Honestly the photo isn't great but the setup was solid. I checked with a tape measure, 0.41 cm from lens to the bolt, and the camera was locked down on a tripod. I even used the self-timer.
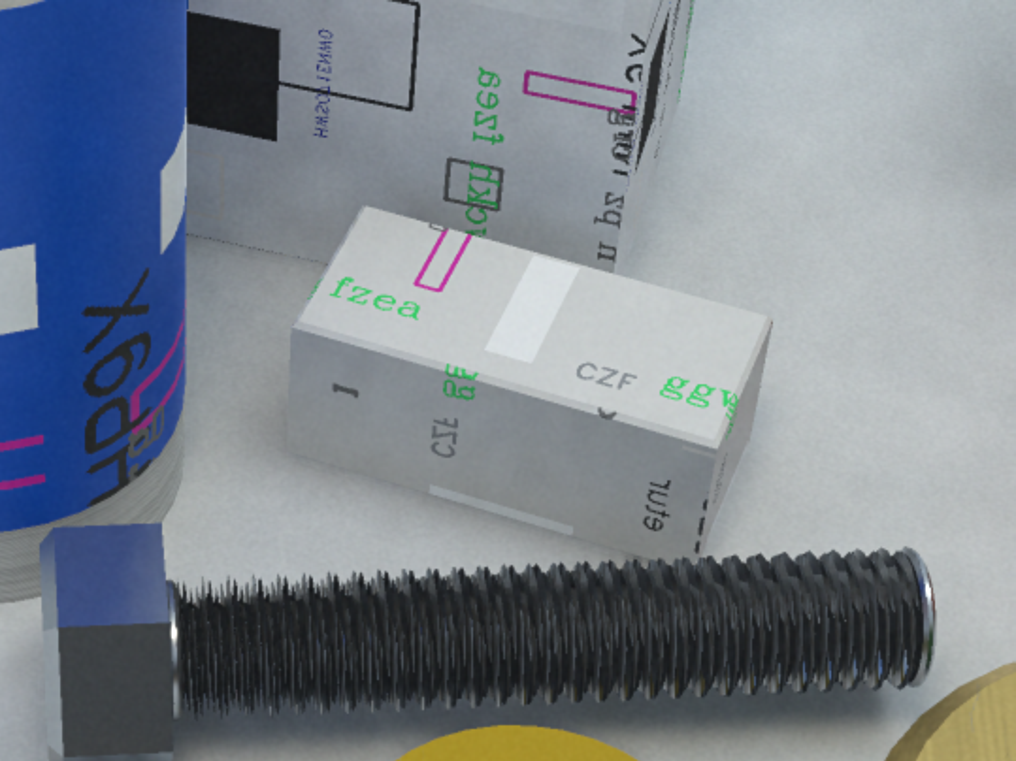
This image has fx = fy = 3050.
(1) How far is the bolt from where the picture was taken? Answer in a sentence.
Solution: That 0.41 cm doesn't fit this picture. I'd estimate 0.409m.
